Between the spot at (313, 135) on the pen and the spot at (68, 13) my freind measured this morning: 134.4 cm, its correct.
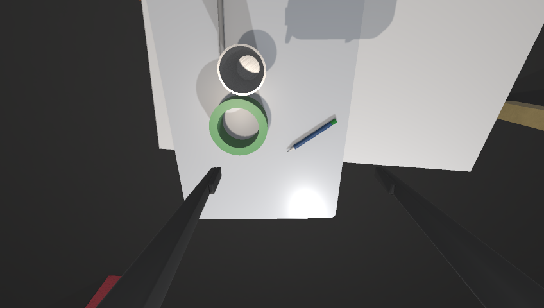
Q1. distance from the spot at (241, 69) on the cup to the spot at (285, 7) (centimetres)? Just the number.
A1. 11.3

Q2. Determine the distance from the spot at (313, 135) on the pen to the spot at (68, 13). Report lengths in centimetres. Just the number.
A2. 134.4

